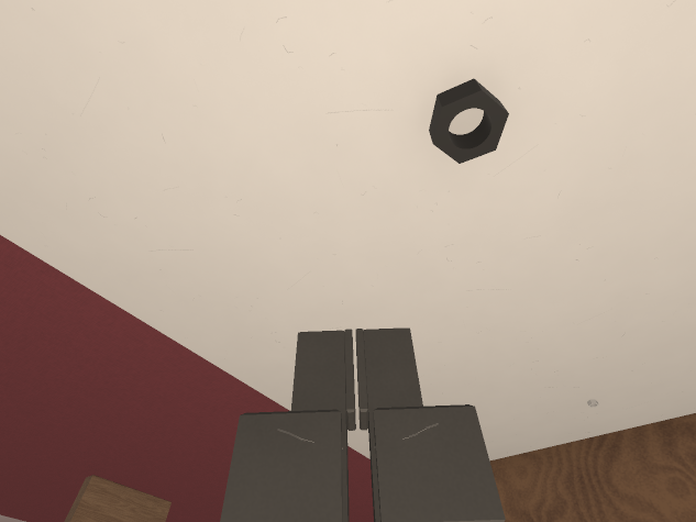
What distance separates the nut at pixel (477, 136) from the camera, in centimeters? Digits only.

24.2

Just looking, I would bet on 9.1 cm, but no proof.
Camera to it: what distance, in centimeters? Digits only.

24.2

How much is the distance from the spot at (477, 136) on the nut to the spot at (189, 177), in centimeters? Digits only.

19.6

